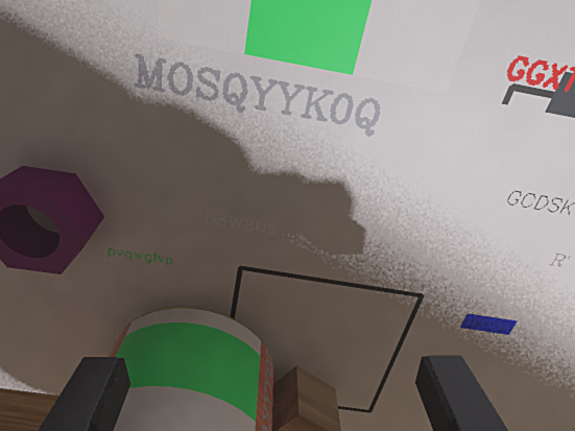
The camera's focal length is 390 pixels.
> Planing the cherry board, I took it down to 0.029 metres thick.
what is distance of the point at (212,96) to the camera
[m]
around 0.123 metres
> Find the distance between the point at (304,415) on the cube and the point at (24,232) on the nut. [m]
around 0.13 metres
